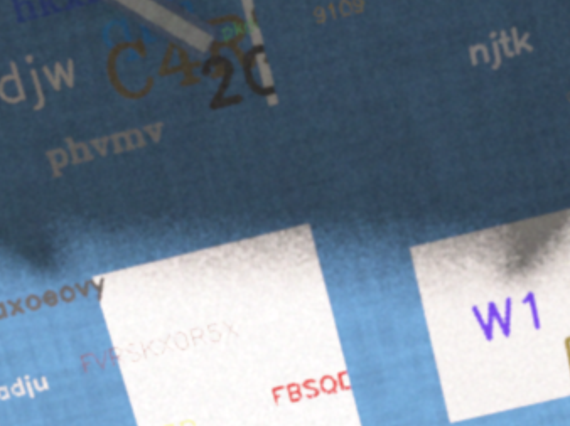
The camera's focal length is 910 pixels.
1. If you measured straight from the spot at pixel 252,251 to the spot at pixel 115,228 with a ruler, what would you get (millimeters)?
32 mm
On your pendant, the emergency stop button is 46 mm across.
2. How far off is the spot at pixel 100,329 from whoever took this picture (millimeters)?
211 mm
